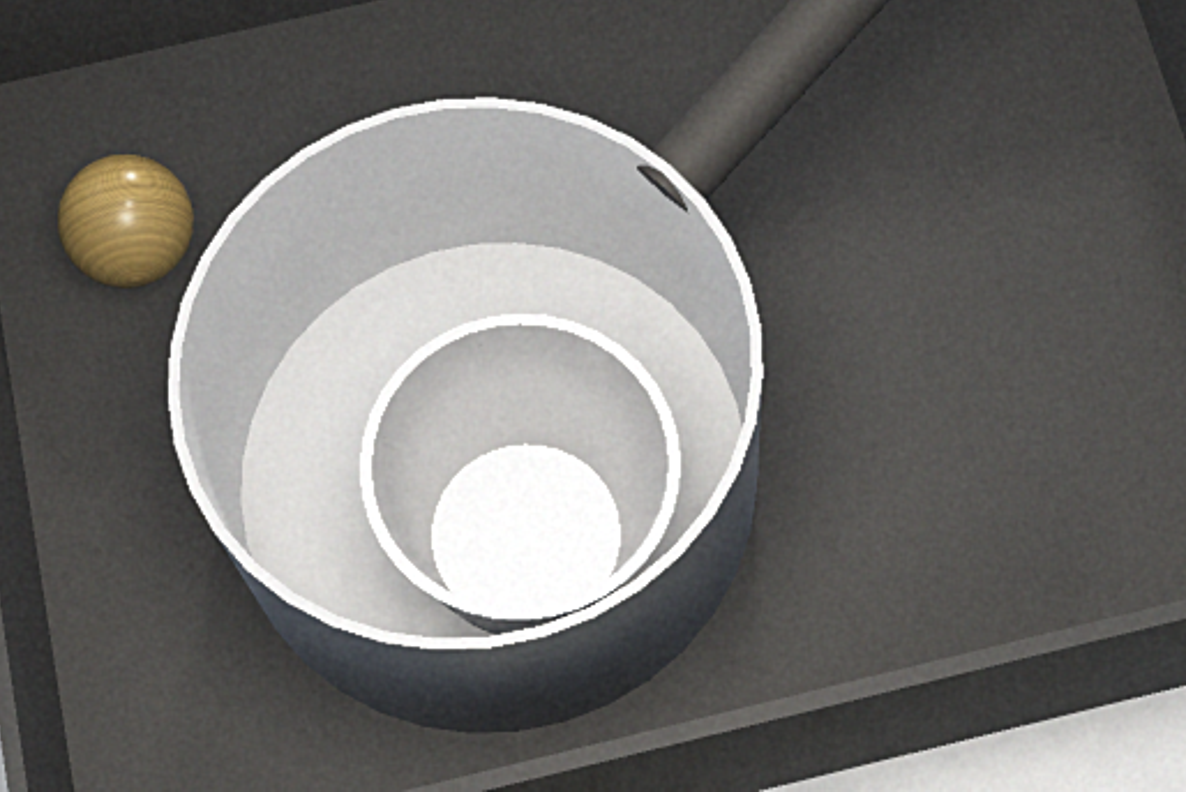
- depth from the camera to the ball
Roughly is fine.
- 37 inches
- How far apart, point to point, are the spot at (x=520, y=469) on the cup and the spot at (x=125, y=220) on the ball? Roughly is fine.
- 6 inches
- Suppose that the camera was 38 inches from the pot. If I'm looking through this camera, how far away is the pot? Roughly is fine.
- 38 inches
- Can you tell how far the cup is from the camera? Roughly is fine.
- 36 inches
